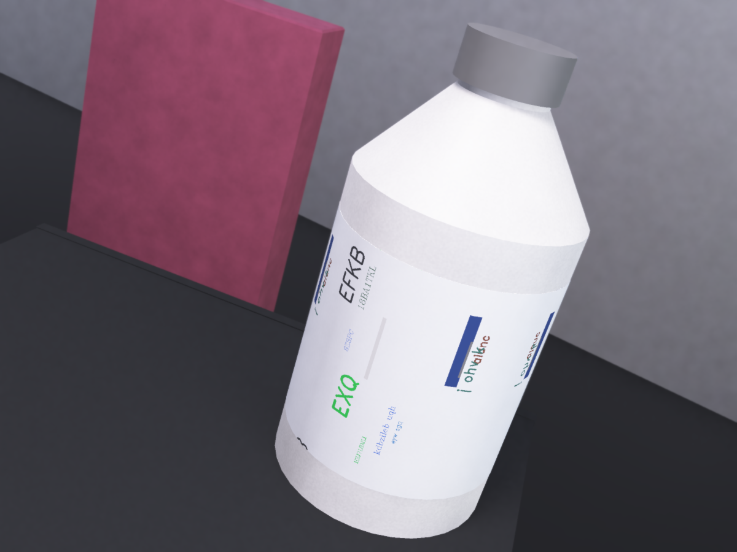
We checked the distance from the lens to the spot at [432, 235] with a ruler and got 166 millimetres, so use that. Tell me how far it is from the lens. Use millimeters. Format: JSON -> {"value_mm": 166}
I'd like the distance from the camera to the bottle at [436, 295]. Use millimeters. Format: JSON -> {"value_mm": 170}
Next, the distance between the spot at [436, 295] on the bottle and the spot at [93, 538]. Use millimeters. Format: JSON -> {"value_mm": 89}
